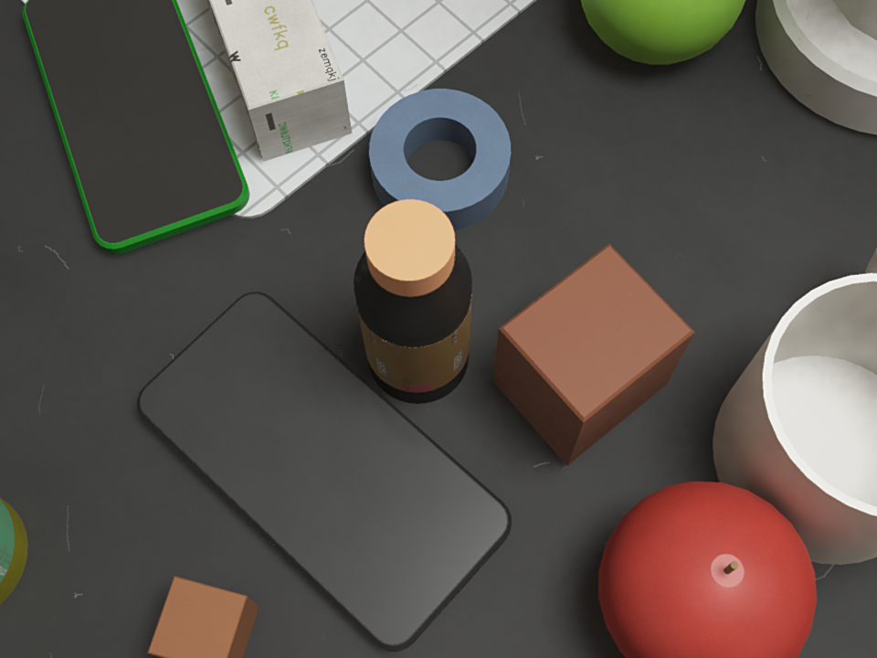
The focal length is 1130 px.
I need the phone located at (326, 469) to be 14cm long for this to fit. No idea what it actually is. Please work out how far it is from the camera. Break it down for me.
Physical span: about 15.1 cm
Endpoints: (195, 338), (458, 592)
Span in the image = sqrt((458 - 195)^2 + (592 - 338)^2) = 366 px
Distance = focal length * physical span / span in the image = 1130 * 15.1 / 366 = 46.6 cm
